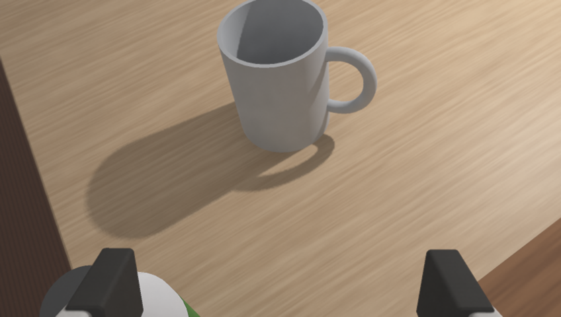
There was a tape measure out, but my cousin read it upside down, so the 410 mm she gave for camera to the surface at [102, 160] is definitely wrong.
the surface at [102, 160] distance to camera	369 mm.
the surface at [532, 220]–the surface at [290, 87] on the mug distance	190 mm.
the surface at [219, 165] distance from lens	353 mm.
